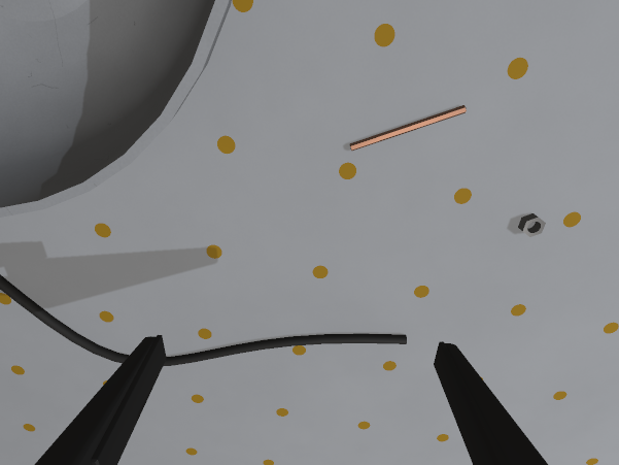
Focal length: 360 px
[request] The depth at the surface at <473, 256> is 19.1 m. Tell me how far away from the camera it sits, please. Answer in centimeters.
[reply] About 19.1 cm, going by the photo. Is 19.1 m a typo?
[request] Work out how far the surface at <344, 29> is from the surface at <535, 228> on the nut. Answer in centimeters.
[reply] ~13.2 cm
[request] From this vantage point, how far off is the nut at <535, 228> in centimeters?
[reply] ~18.1 cm
